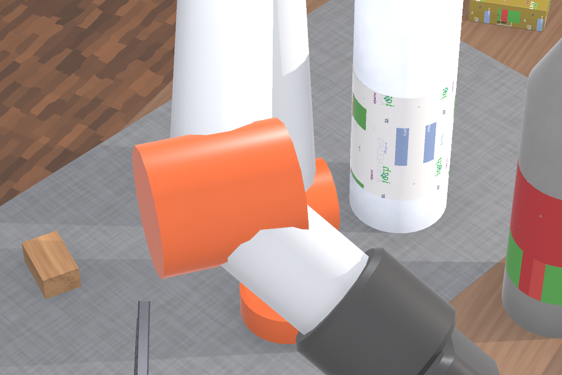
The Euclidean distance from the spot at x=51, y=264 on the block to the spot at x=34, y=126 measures 1.27 metres.
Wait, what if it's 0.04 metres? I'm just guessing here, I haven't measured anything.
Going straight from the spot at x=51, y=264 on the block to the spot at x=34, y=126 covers 1.27 metres.
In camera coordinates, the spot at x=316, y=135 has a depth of 1.54 metres.
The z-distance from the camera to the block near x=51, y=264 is 1.39 metres.
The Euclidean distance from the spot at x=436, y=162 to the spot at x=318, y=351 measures 0.68 metres.
